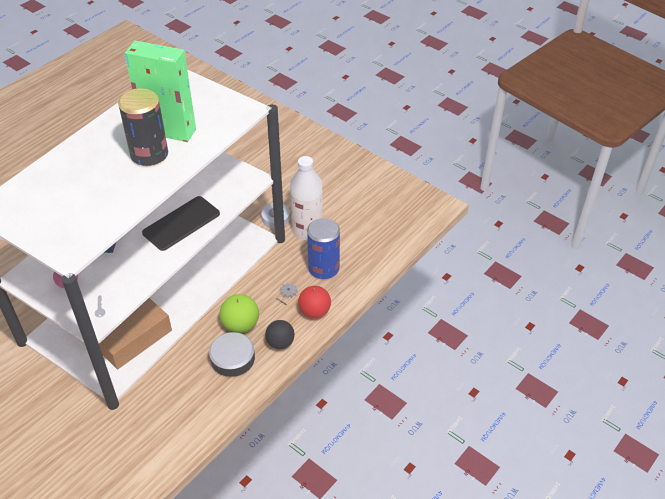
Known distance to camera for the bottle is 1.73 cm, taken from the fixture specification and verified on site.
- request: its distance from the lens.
I think there's been a mix-up: it looks like 1.73 meters, not 1.73 cm.
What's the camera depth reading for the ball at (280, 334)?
1.59 meters.
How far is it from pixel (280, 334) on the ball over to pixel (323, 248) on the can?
0.2 meters.
